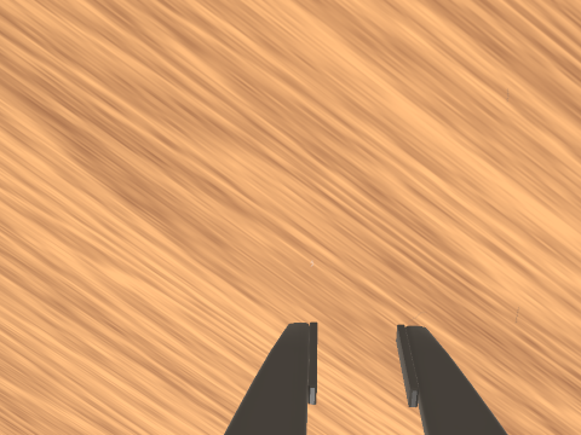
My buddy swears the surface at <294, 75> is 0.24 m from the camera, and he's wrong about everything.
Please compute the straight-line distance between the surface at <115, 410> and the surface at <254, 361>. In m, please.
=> 0.07
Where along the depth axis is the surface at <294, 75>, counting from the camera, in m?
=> 0.21
